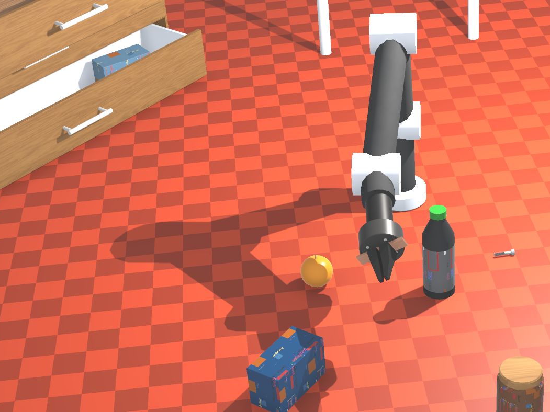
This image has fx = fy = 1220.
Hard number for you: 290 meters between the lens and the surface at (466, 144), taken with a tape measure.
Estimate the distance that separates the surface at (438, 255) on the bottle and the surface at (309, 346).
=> Around 0.31 meters, point to point.
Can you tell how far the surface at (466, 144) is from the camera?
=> About 2.68 meters, going by the photo. Is 290 meters a typo?
